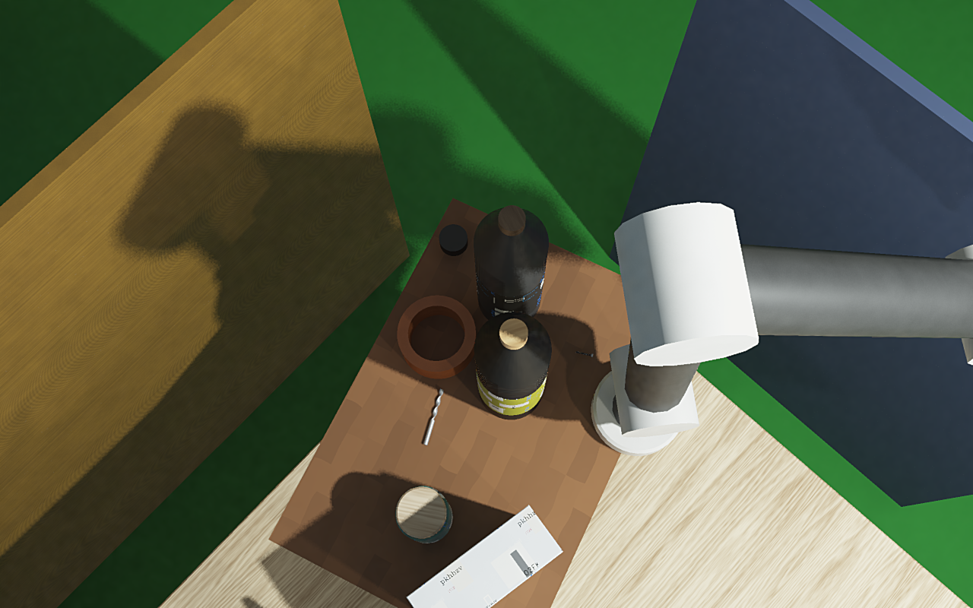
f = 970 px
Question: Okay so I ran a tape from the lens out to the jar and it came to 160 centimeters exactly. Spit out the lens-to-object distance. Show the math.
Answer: Depth = 160.0 cm, as given
Answer: 160.0 cm
